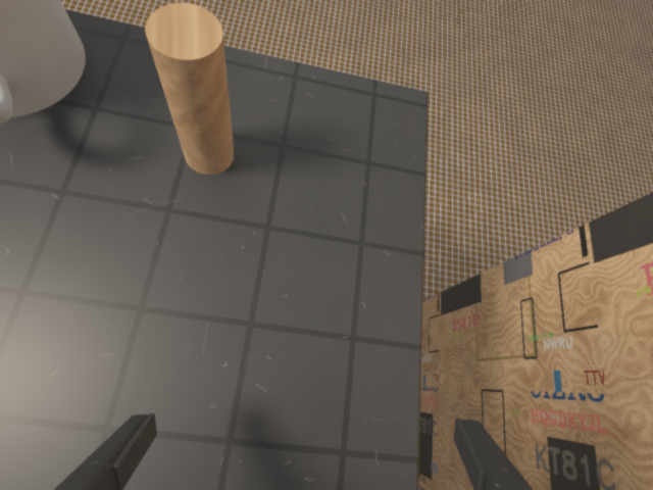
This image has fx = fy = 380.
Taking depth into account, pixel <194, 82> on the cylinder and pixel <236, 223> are 78 millimetres apart.
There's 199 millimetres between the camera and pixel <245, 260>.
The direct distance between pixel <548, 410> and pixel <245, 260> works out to 425 millimetres.
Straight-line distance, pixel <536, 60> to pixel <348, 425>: 1370 millimetres.
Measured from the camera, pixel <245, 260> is 199 millimetres away.
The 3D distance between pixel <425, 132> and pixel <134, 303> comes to 197 millimetres.
